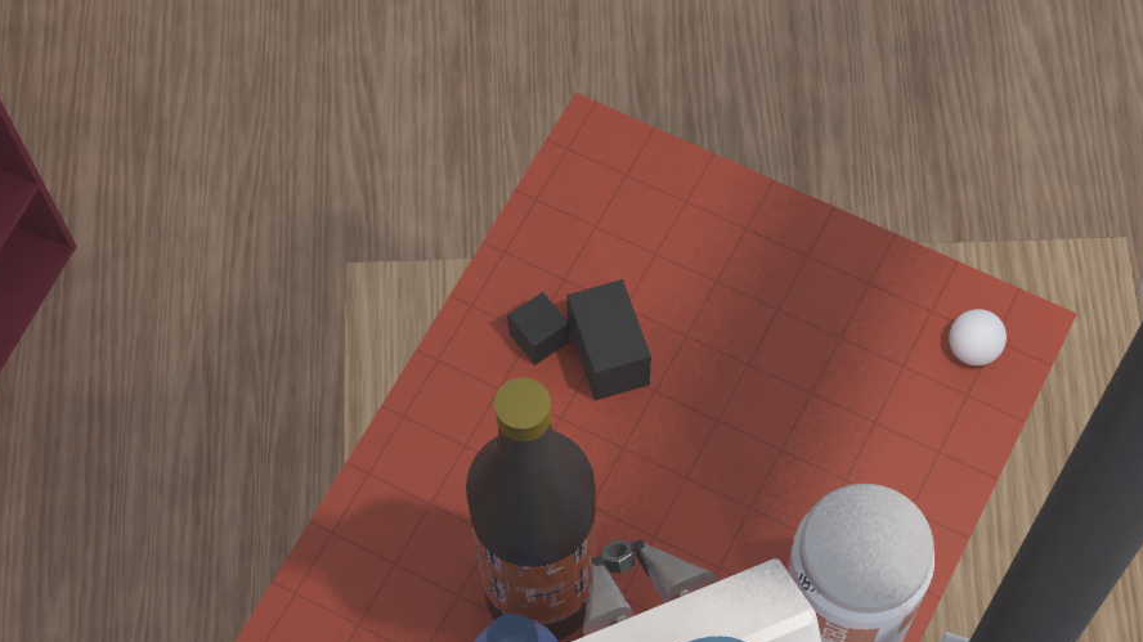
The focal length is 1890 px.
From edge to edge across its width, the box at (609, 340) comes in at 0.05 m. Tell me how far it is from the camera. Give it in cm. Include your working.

Physical size ≈ 5.0 cm (as stated)
Edge pixels: (577, 350), (640, 328)
Size in the image = √((640 − 577)² + (350 − 328)²) = 67 px
Depth = focal length × physical size / size in the image = 1890 × 5.0 / 67 = 141.0 cm
